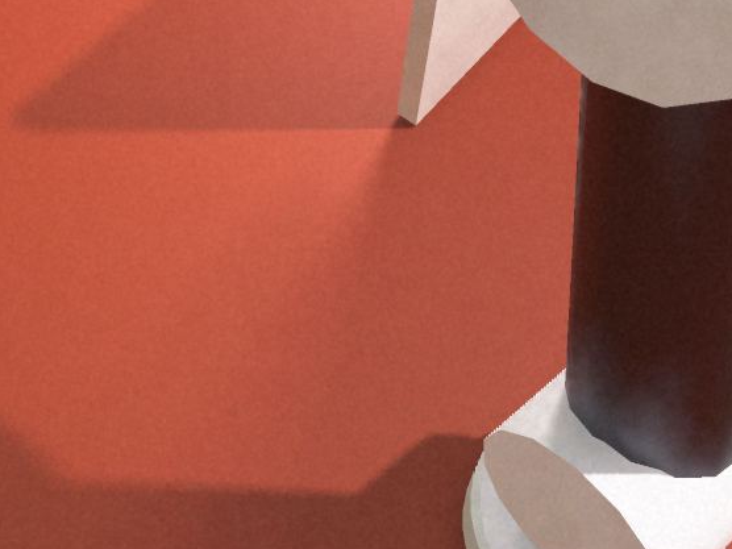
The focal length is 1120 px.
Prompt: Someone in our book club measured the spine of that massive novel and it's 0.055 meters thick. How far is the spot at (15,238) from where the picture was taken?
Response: 0.617 meters

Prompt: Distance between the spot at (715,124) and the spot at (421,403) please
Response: 0.331 meters

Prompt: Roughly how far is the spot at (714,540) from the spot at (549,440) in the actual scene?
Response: 0.071 meters

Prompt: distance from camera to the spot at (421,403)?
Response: 0.585 meters

